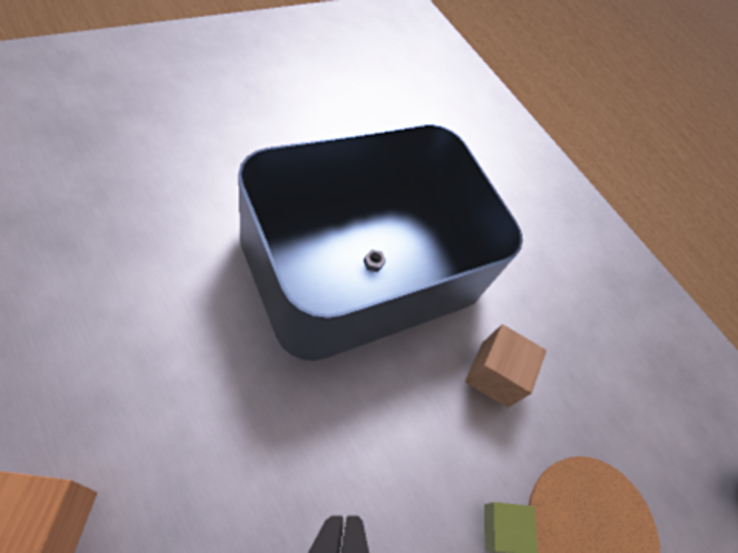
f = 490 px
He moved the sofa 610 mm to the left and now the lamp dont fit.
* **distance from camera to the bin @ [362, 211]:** 419 mm
